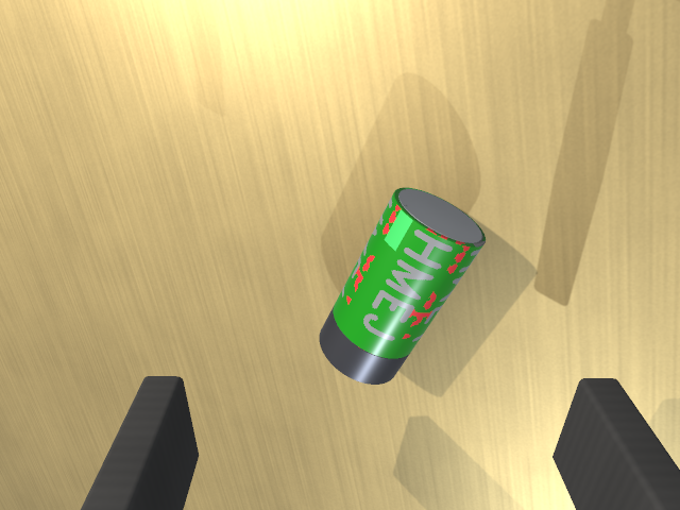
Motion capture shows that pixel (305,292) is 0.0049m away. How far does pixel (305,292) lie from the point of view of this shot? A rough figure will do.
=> I think there's been a mix-up: it looks like 0.16m, not 0.0049m.
